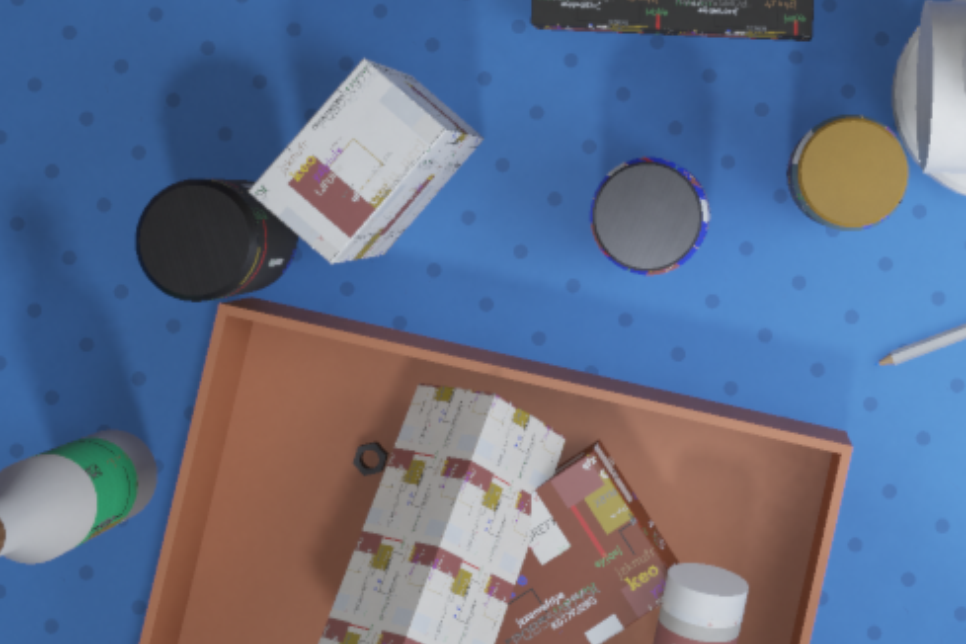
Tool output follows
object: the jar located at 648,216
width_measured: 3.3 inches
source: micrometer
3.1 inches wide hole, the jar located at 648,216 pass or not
no
